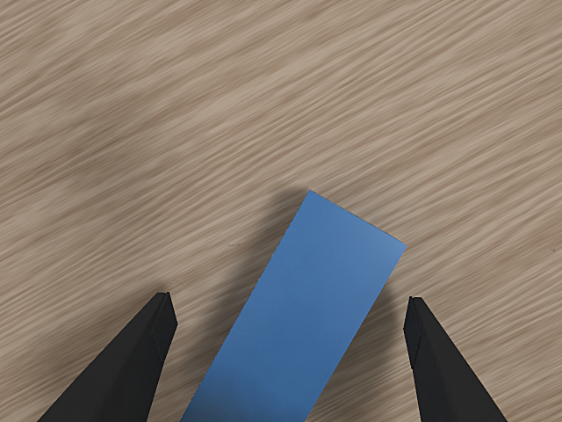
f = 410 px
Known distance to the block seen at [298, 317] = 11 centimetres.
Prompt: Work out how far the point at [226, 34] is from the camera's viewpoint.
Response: It's 12.8 centimetres away.

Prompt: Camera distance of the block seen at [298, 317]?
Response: 11 centimetres, going by the figure you gave.

